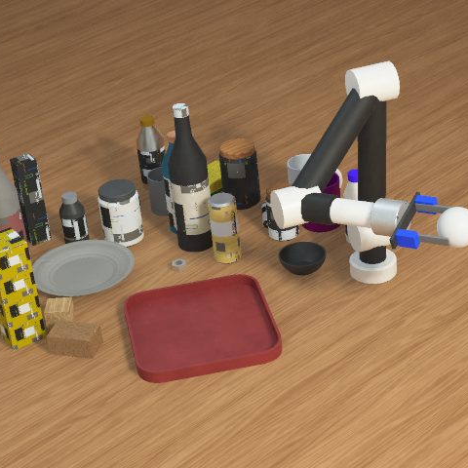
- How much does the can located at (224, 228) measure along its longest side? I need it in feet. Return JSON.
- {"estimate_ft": 0.5}
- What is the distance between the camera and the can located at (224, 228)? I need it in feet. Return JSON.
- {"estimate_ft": 7.4}
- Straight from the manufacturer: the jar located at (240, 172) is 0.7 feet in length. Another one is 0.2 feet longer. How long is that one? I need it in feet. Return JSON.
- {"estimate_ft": 0.9}
